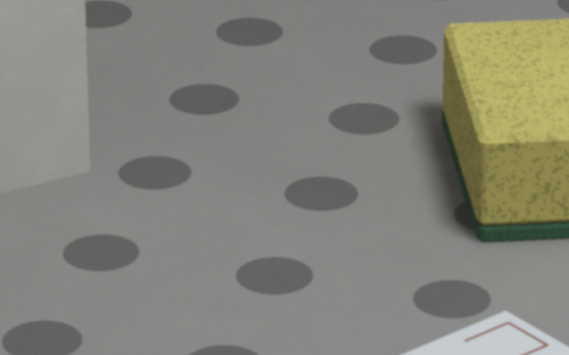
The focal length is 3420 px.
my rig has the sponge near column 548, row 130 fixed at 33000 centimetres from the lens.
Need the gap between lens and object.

Roughly 111.1 centimetres. The 33000 centimetres figure must have the wrong number or unit.

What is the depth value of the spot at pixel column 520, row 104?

Around 112.8 centimetres

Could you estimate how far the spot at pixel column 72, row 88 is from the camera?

Around 115.3 centimetres

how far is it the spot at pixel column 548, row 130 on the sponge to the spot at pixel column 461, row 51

Around 6.6 centimetres

